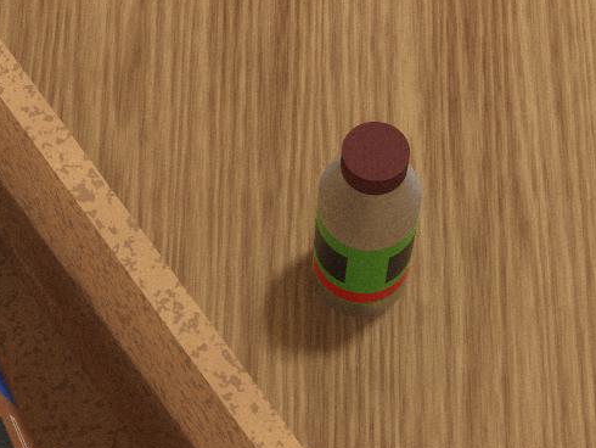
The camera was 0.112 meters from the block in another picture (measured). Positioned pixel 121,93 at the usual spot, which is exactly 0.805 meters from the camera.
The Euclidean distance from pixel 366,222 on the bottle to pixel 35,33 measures 0.217 meters.
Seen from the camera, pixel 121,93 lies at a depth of 0.805 meters.
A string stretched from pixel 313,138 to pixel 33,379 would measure 0.167 meters.
